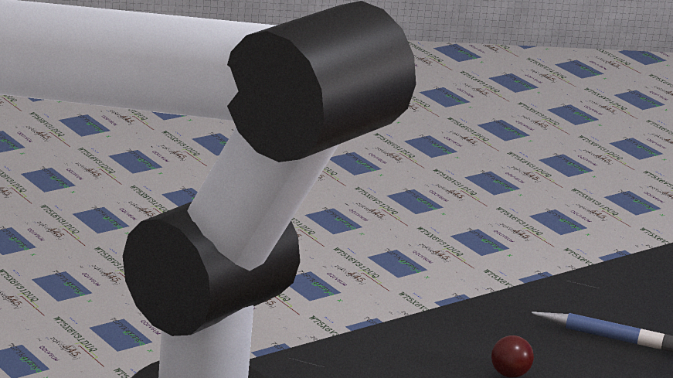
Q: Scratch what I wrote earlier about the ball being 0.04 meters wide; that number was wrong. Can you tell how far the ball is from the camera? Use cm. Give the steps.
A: Physical size ≈ 3.8 cm
Opposite edges: (491, 356), (533, 356)
Apparent size = 533 - 491 = 42 px
Focal length ≈ 2150 px
Depth = focal length · physical size / apparent size = 2150 · 3.8 / 42 = 194.5 cm
